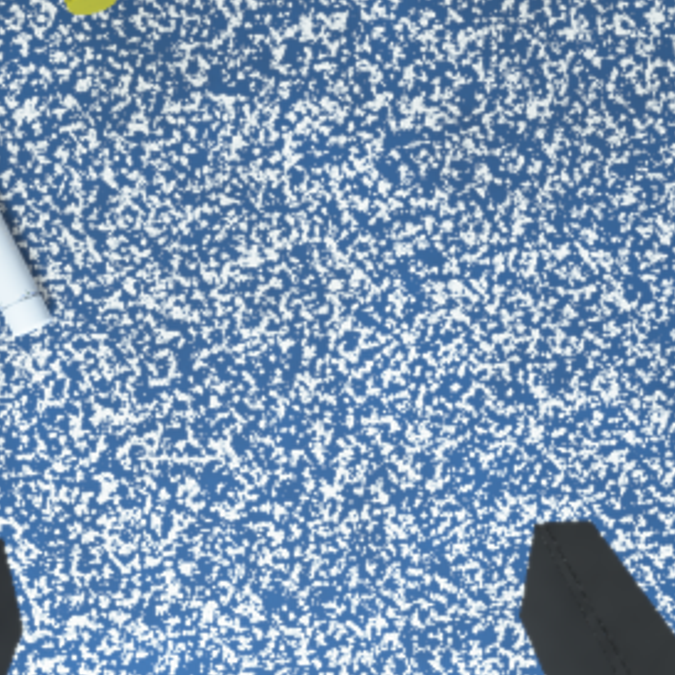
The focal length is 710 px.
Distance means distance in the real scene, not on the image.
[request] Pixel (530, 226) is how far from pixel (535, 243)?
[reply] 7 mm.
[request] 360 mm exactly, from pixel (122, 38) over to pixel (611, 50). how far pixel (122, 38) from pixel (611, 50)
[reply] 360 mm.
